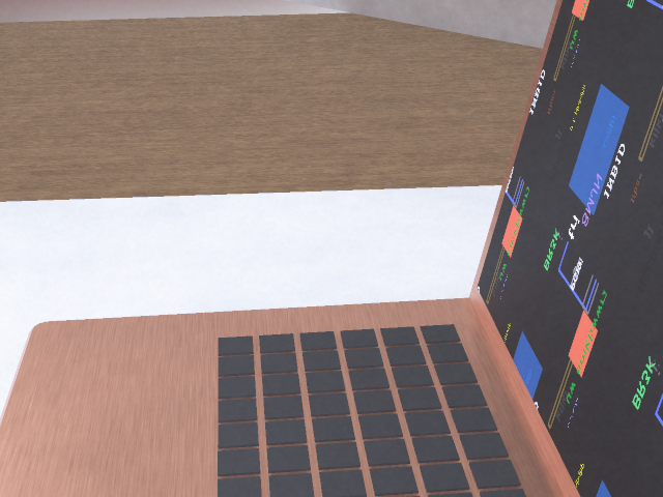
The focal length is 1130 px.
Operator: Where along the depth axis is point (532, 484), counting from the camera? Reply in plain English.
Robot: 41.6 cm or so.
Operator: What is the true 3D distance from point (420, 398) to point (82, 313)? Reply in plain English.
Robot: Just about 20.1 cm.
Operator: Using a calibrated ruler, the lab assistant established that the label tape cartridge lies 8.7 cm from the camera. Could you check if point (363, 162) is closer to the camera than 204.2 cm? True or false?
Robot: false
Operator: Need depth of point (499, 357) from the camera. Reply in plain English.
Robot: Looks like 50.4 cm.
